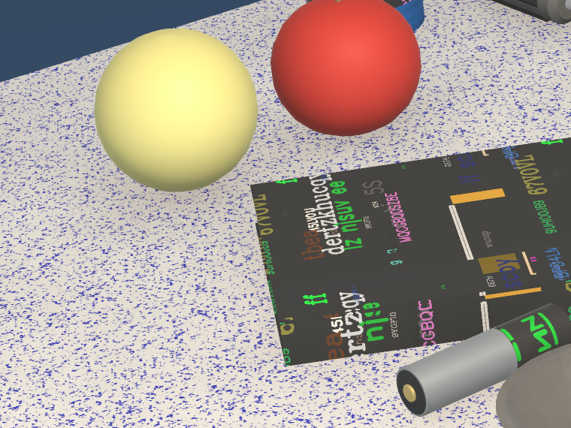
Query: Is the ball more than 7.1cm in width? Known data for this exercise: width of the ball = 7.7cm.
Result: Yes
